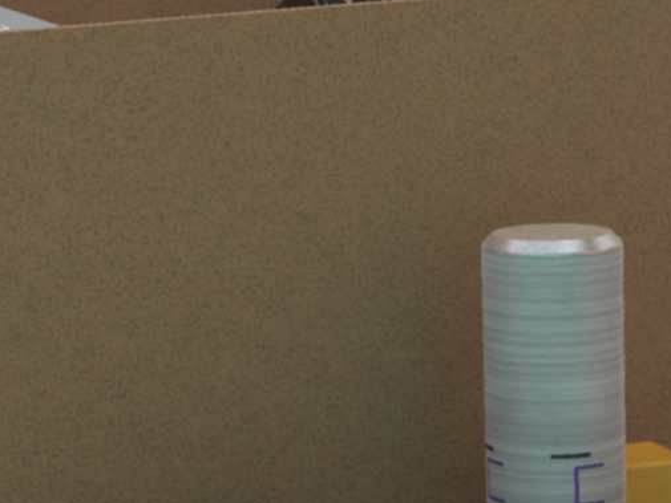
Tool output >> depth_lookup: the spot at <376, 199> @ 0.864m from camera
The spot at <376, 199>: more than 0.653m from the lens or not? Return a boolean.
True
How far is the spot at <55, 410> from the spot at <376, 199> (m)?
About 0.122m
